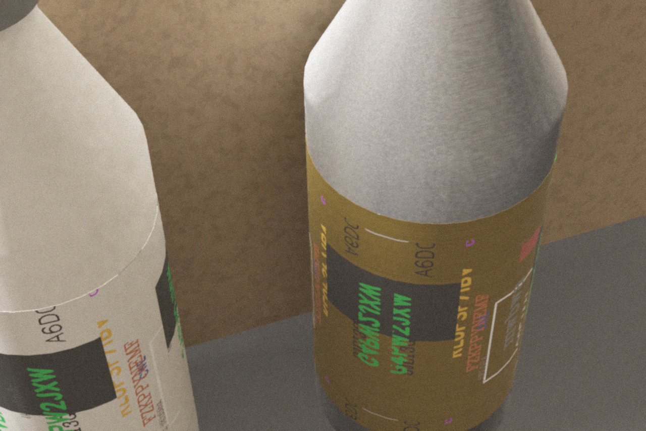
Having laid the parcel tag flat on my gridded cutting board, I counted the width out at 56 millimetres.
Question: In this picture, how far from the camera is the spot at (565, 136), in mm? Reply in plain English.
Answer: It's 377 millimetres away.

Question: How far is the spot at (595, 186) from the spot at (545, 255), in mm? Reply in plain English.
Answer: Just about 32 millimetres.

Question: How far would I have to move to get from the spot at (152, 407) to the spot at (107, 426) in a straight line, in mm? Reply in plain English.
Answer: About 14 millimetres.

